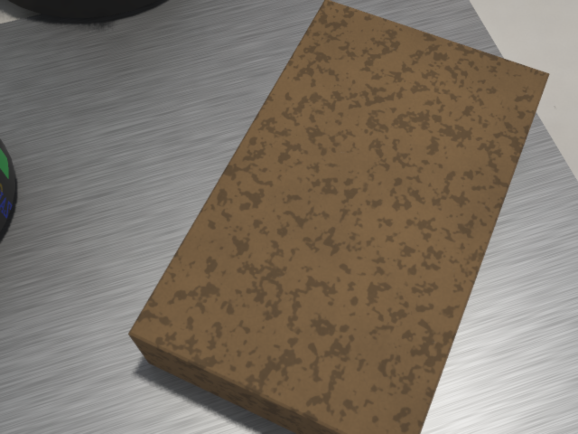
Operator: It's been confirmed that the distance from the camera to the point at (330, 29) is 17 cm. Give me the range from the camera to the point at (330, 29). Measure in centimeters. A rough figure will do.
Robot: 17 cm.
